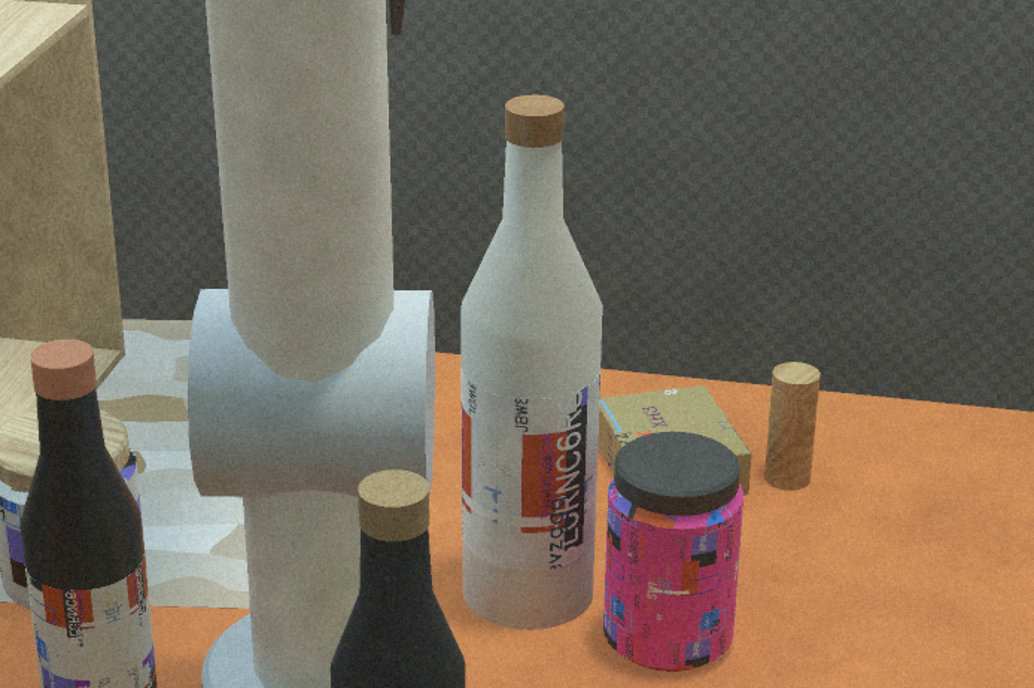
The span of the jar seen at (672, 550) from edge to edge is 0.069 meters.
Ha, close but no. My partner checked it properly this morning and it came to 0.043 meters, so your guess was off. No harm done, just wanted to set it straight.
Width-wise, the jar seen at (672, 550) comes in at 0.043 meters.
